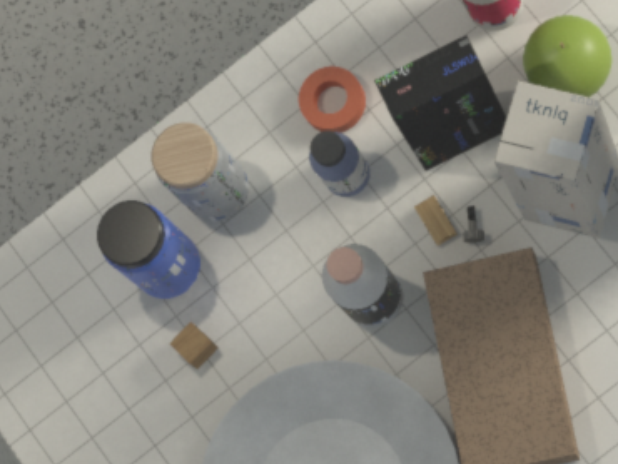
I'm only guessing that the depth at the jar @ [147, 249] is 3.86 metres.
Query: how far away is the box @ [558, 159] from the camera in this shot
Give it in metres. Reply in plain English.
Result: About 2.1 metres.
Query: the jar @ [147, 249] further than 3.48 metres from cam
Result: No.
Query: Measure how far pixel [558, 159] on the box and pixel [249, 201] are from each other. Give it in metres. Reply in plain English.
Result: Approximately 0.37 metres.
